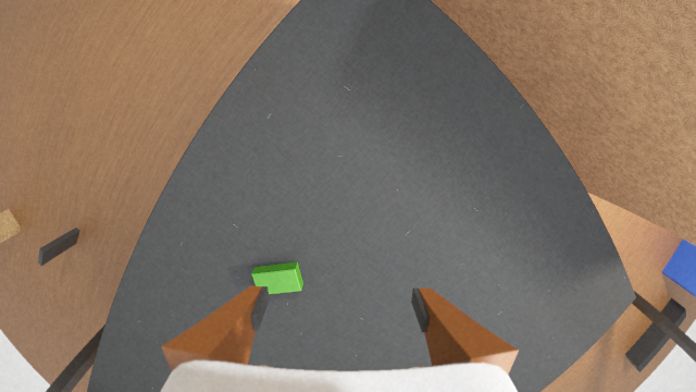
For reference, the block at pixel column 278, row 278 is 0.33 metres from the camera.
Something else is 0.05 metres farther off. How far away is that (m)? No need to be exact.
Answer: 0.38 metres
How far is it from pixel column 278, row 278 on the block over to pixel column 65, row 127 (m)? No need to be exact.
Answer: 1.77 metres
